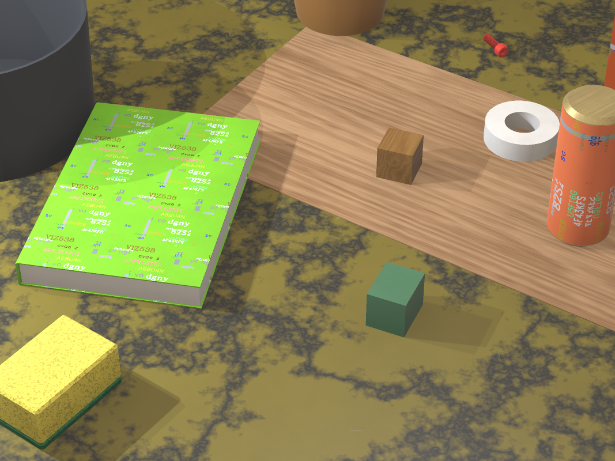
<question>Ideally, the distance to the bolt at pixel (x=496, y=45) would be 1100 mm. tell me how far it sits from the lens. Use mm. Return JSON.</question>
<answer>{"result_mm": 1498}</answer>
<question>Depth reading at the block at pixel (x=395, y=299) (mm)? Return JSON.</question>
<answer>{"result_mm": 1189}</answer>
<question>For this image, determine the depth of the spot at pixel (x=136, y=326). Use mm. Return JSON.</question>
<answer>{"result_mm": 1216}</answer>
